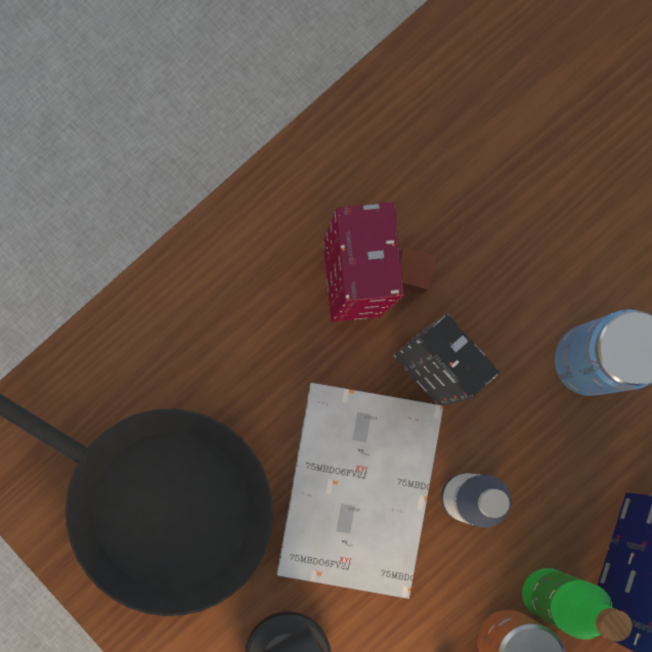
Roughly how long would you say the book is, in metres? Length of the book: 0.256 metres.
0.256 metres
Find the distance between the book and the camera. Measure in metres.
1.364 metres
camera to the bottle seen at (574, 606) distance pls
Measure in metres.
1.209 metres
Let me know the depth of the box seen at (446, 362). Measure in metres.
1.192 metres
